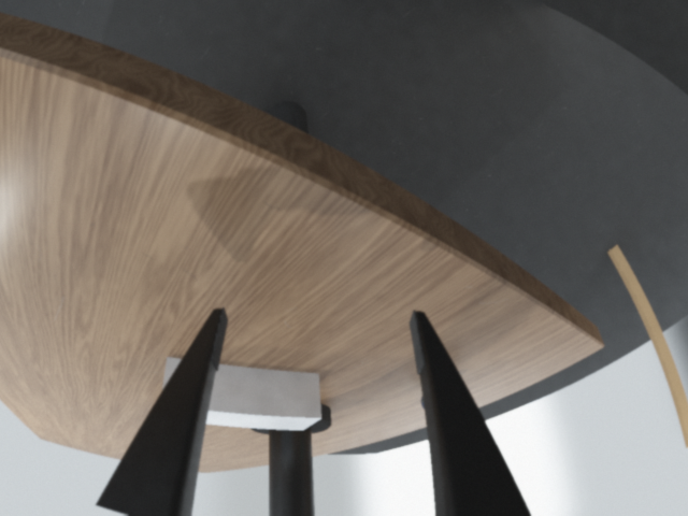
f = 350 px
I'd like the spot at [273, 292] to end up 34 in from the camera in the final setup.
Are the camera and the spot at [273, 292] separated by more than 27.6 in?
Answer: Nope.
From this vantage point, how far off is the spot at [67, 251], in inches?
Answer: 5.1 in.
